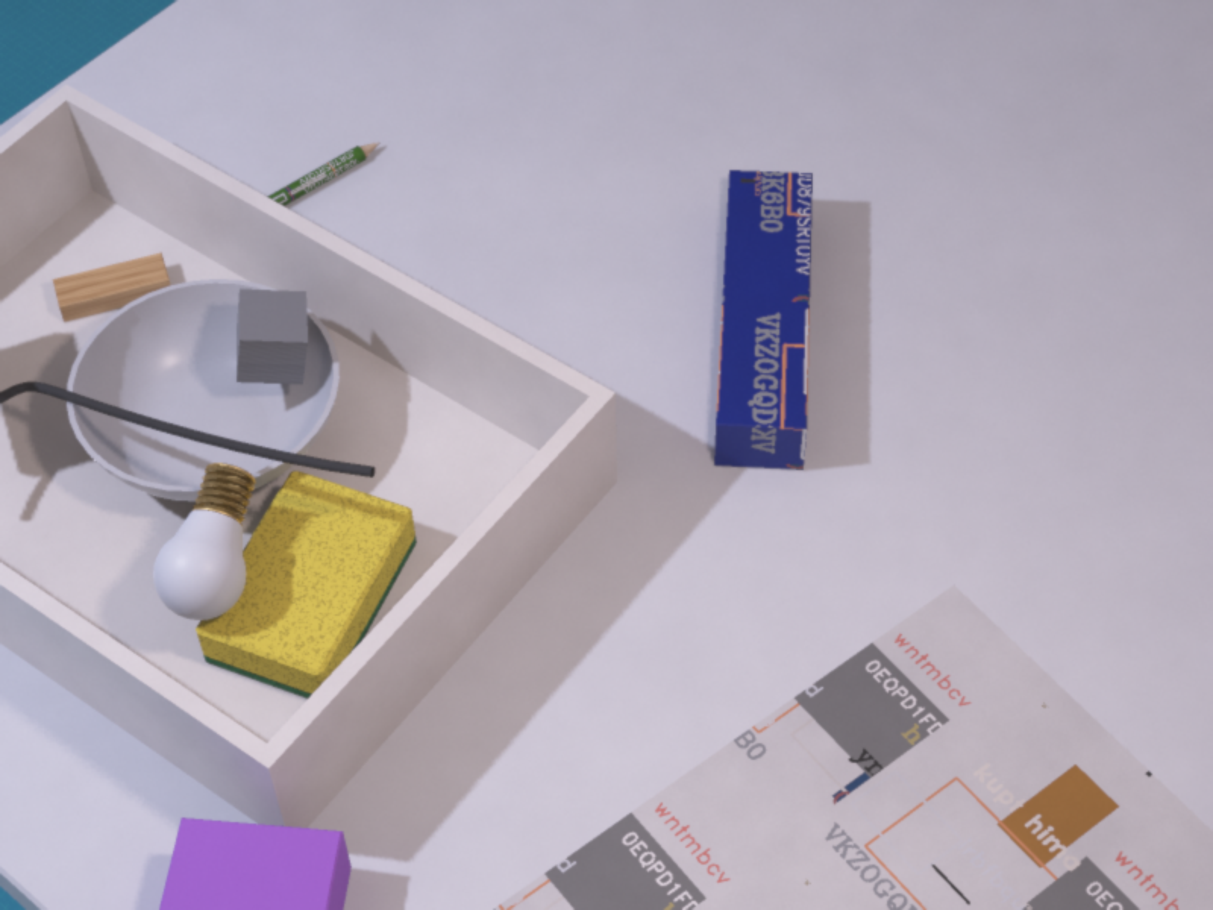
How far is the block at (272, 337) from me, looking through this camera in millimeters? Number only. 1145
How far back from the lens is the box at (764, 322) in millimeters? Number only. 1188
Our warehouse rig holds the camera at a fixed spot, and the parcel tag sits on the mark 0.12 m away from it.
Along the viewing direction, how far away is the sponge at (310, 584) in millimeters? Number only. 1097
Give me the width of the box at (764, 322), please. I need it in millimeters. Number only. 46
